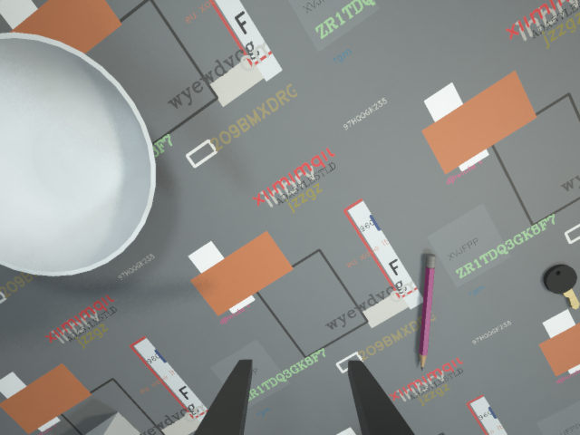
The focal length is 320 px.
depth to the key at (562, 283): 10.5 inches
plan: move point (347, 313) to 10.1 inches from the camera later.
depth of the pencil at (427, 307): 10.5 inches
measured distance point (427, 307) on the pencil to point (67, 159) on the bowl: 12.1 inches
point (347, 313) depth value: 10.8 inches
